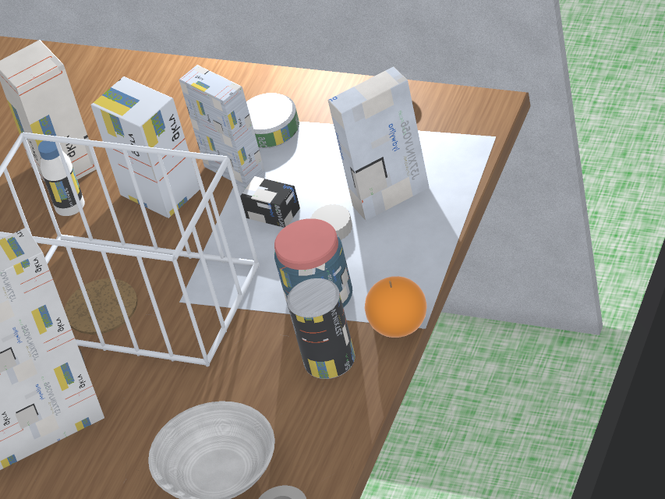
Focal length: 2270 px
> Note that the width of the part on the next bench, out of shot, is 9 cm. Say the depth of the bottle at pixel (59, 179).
312 cm.
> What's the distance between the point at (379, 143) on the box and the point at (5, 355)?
About 58 cm apart.
